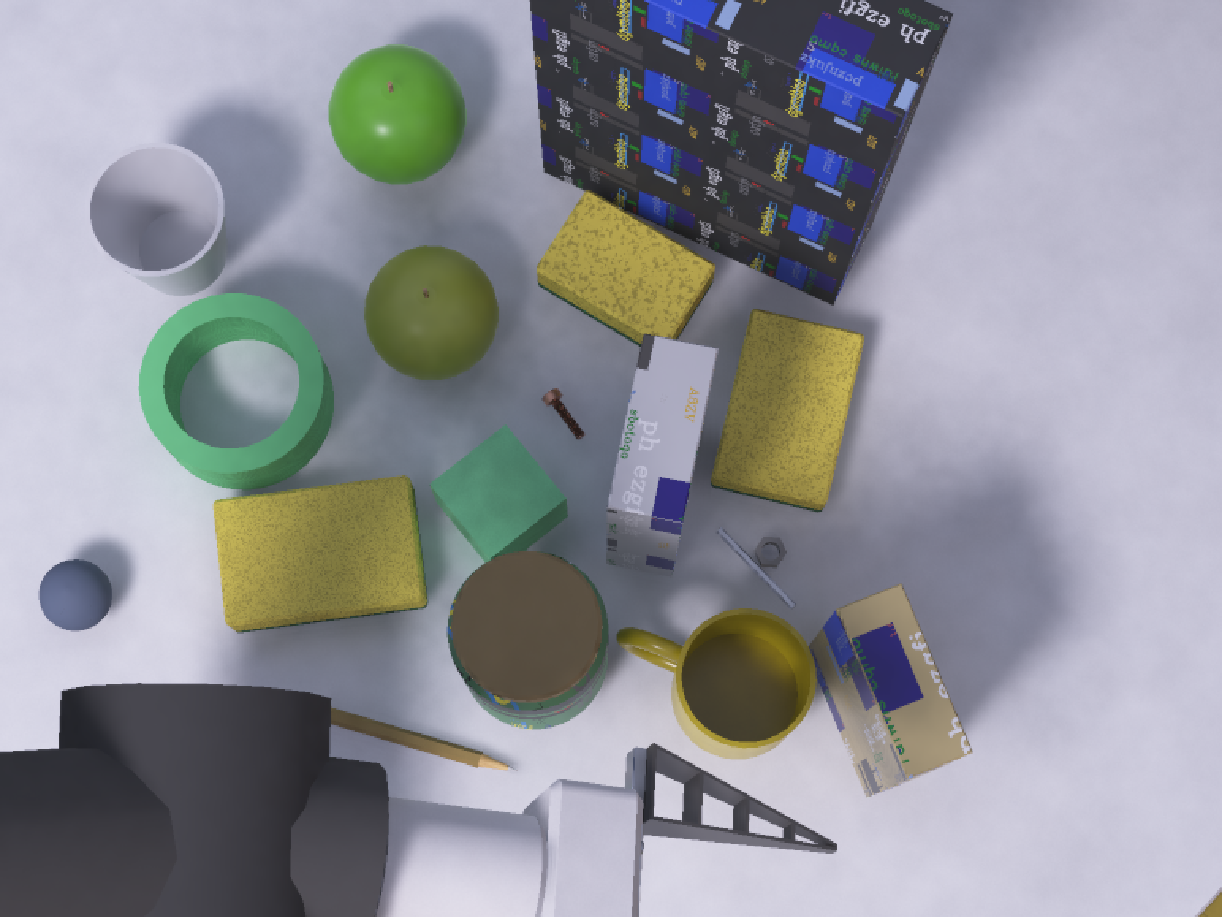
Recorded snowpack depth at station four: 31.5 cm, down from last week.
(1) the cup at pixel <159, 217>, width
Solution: 8.2 cm
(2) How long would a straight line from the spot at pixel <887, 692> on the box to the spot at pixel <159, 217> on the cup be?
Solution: 52.5 cm
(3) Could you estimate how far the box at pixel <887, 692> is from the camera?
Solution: 104.6 cm
